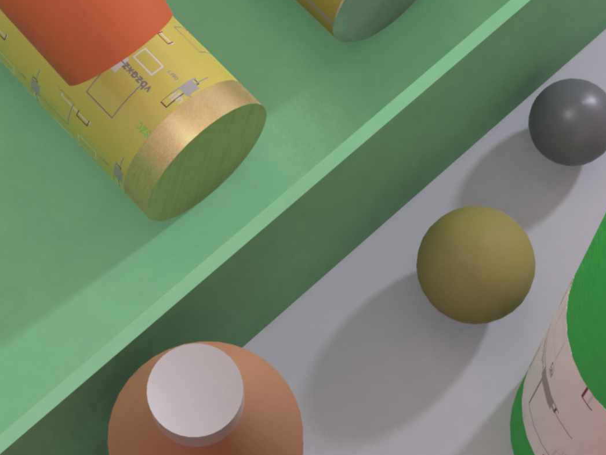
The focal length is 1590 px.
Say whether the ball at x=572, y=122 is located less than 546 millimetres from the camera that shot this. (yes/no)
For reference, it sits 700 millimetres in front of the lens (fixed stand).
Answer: no
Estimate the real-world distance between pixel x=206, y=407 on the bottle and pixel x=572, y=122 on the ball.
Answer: 277 millimetres
